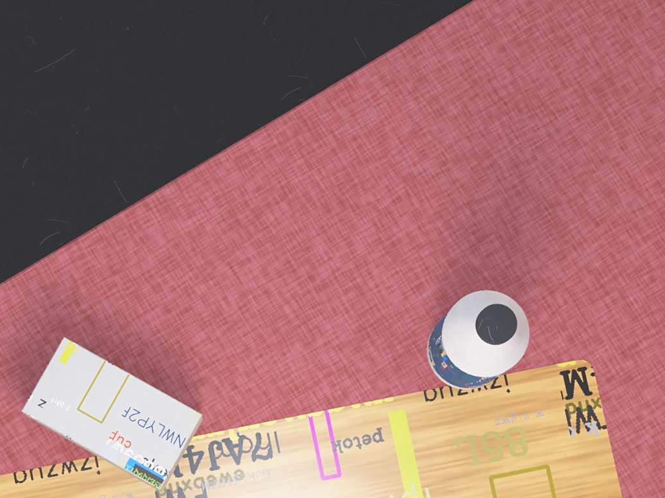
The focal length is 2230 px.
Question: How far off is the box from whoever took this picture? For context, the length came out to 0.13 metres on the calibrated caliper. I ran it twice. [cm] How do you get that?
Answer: True size = 13.0 cm (from the question)
Endpoints: (42, 374), (183, 454)
Apparent size = sqrt((183 - 42)^2 + (454 - 374)^2) = 162 px
Depth = focal length * true size / apparent size = 2230 * 13.0 / 162 = 179.0 cm
